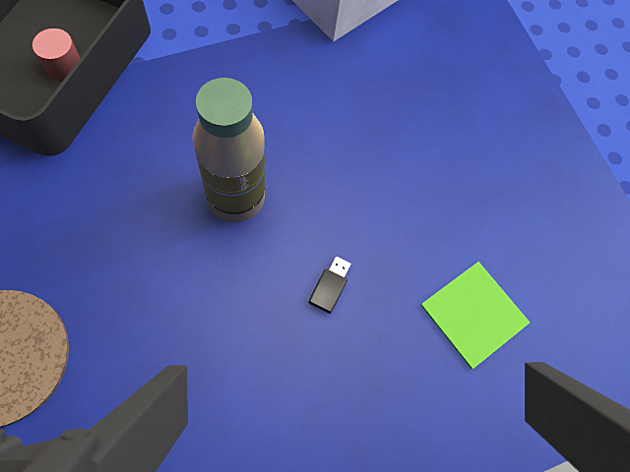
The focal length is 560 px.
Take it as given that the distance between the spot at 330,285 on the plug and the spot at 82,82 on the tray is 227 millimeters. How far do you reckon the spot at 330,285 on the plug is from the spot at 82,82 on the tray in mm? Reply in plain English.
The straight-line distance between the spot at 330,285 on the plug and the spot at 82,82 on the tray is 227 millimeters.
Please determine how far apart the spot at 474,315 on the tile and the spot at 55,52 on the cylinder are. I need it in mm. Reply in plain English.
The vector from the spot at 474,315 on the tile to the spot at 55,52 on the cylinder has a length of 356 millimeters.
